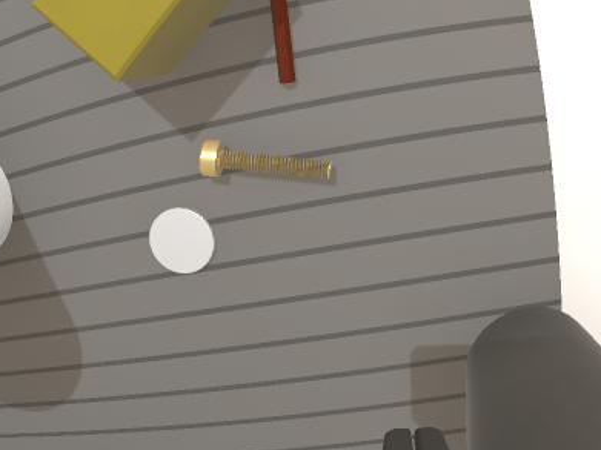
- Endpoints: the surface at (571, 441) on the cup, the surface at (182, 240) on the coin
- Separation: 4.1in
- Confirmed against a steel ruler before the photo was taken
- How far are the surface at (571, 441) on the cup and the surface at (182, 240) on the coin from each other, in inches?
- No need to estimate: it's 4.1in.
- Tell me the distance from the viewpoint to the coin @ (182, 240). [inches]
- 6in from the camera.
